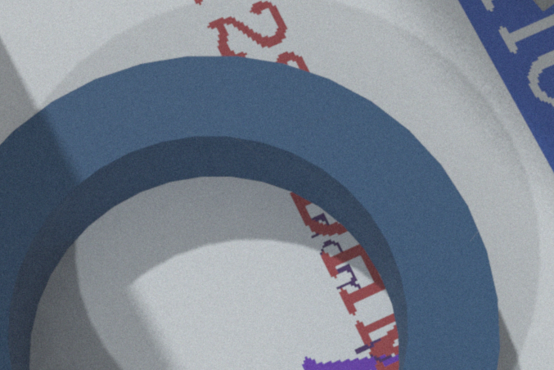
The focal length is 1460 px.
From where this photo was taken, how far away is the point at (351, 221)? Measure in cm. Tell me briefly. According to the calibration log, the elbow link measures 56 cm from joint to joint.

About 29.9 cm from the camera.

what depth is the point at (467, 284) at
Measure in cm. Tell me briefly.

27.8 cm from the camera.

